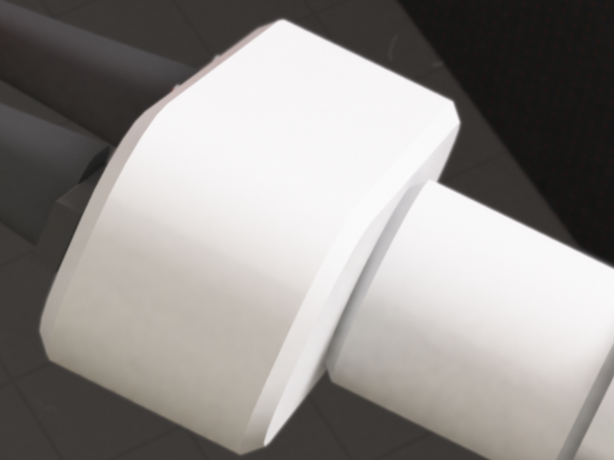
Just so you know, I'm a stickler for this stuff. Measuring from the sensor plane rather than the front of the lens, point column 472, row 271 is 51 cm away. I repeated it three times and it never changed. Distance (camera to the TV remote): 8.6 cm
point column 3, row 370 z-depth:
82.2 cm
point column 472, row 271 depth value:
51 cm
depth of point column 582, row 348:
50.7 cm
